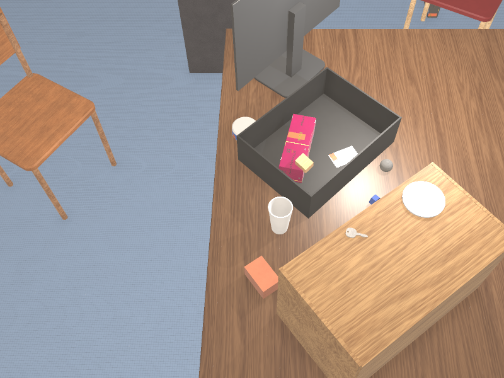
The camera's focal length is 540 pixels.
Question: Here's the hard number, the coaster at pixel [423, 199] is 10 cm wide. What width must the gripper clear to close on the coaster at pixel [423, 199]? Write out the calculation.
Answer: Real size = 10.0 cm, as given
There's nothing to calculate: the width is 10.0 cm.
